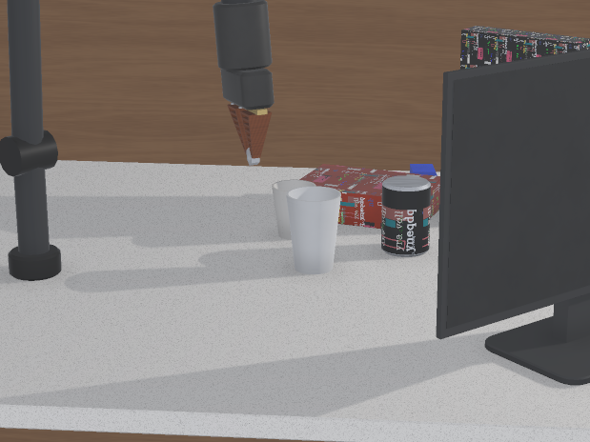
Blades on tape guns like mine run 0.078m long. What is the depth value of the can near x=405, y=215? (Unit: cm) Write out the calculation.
Real span ≈ 7.2 cm
Edge pixels: (381, 216), (429, 216)
Span in the image = 429 − 381 = 48 px
Focal length ≈ 1450 px
Distance = focal length × real span ÷ span in the image = 1450 × 7.2 ÷ 48 = 217.5 cm
